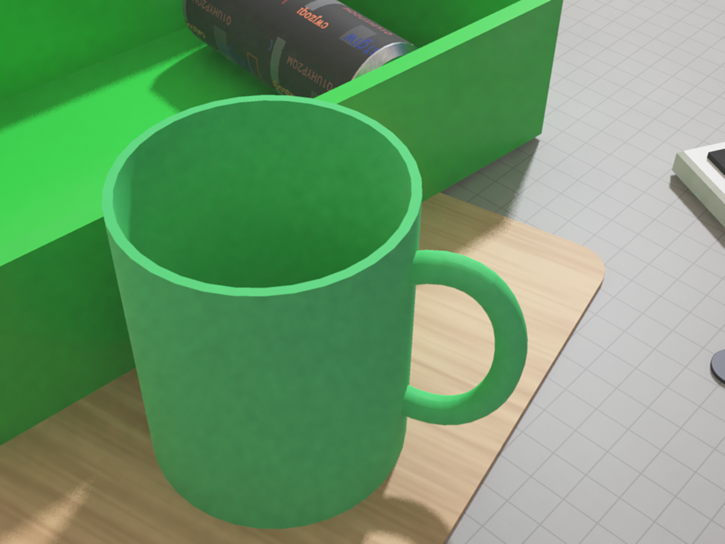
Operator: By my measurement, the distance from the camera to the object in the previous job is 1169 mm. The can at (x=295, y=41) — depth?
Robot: The camera is 465 mm from the can at (x=295, y=41).
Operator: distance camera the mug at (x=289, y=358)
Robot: I'd say 277 mm.
